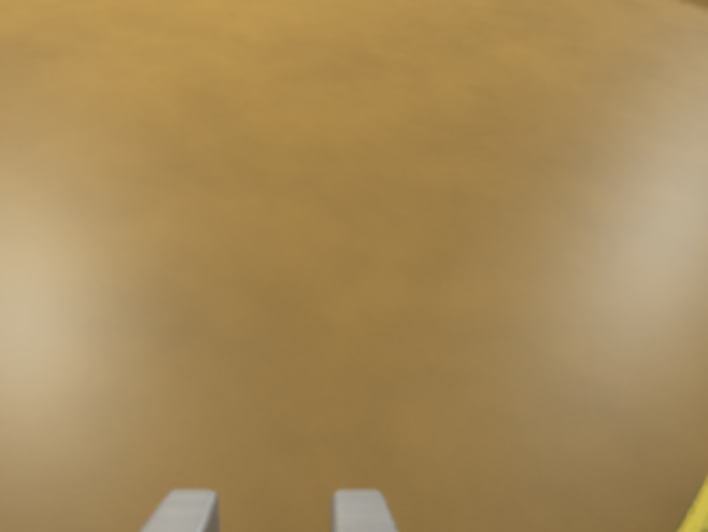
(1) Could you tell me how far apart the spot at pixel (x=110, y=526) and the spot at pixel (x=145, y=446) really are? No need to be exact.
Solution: Approximately 2 centimetres.
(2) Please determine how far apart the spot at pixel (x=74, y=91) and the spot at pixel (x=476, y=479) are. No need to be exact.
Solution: Approximately 22 centimetres.
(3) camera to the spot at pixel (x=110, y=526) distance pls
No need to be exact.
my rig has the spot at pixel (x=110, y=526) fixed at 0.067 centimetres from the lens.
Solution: About 17 centimetres, going by the photo. Is 0.067 centimetres a typo?
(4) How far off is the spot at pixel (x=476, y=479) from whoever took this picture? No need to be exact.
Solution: Approximately 19 centimetres.
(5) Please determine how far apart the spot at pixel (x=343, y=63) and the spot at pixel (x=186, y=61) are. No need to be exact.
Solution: Approximately 7 centimetres.
